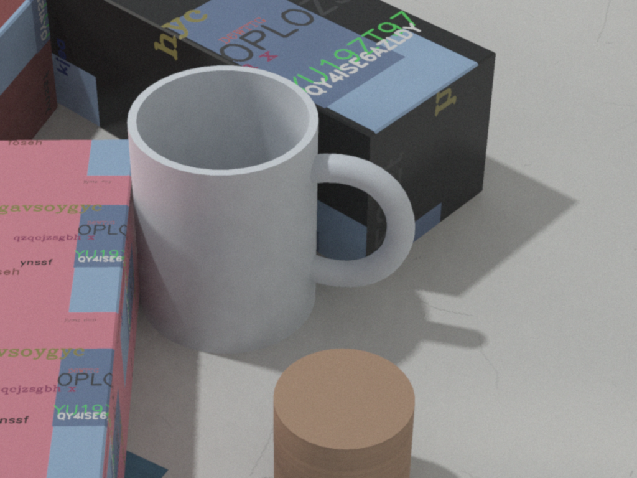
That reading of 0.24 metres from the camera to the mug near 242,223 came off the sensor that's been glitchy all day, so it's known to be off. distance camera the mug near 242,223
0.547 metres.

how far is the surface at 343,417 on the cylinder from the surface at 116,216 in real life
0.116 metres.

